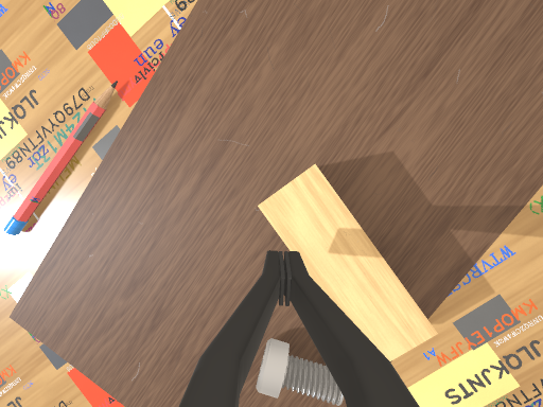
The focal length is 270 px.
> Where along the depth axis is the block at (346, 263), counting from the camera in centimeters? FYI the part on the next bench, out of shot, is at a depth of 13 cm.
Its depth is about 14.1 cm.
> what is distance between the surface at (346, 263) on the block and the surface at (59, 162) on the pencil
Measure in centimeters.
Roughly 19.9 cm.
